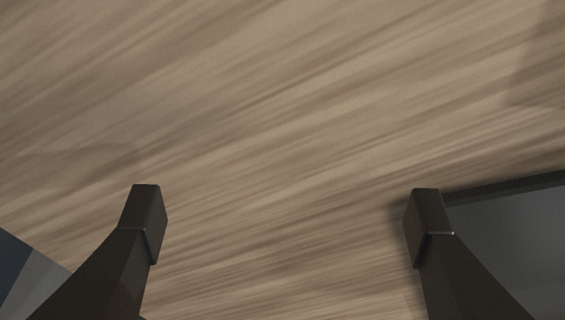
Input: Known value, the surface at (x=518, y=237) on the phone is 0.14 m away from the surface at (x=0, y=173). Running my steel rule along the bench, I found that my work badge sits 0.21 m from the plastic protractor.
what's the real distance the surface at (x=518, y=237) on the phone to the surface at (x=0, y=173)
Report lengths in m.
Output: 0.14 m
